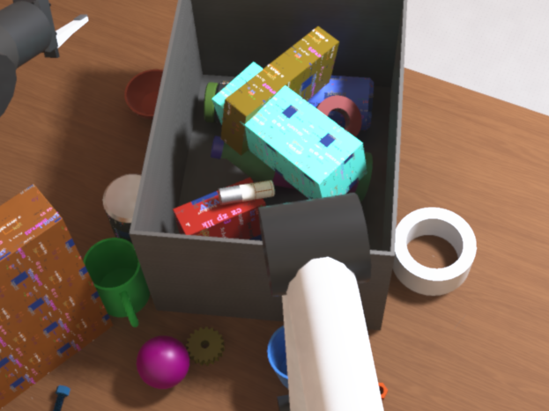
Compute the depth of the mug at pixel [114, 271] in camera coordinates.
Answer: Approximately 1265 millimetres.
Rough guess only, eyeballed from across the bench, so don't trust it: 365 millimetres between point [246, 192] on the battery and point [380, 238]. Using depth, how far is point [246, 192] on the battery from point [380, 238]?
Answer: That's roughly 220 millimetres.
